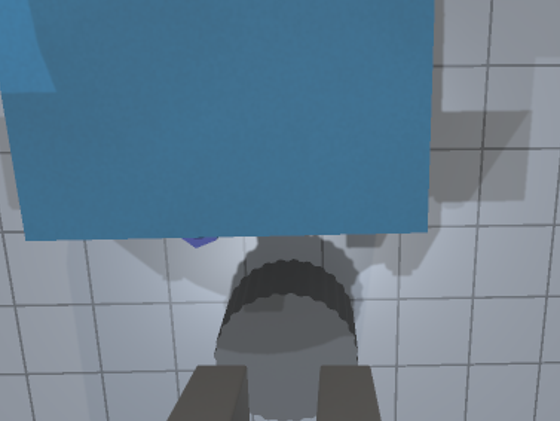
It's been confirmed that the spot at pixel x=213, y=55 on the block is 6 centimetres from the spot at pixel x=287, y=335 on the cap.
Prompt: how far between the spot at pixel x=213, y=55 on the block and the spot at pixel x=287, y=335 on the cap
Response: 6 centimetres

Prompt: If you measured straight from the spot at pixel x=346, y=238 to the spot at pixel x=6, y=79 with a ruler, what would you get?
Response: 7.3 centimetres

